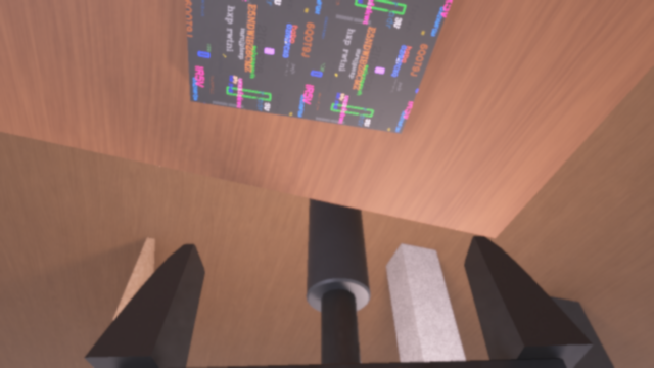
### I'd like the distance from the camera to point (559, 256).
about 178.6 cm

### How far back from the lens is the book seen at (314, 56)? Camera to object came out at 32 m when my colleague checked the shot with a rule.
I think there's been a mix-up: it looks like 32 cm, not 32 m.

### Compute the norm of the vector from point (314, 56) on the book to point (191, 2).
about 9.8 cm

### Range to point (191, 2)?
about 29.1 cm

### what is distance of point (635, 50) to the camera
about 33.8 cm

